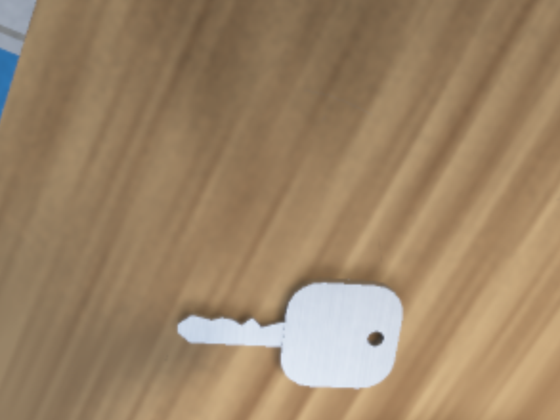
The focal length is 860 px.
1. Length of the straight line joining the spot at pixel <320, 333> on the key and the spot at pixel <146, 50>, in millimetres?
74
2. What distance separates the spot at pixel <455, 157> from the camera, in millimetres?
192
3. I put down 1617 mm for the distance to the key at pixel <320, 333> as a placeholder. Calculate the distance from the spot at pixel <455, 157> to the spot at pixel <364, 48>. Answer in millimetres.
32
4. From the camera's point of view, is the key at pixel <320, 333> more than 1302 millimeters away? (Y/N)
N
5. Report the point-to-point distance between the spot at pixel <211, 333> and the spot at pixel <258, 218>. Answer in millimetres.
29
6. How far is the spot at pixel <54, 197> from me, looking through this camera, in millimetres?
186
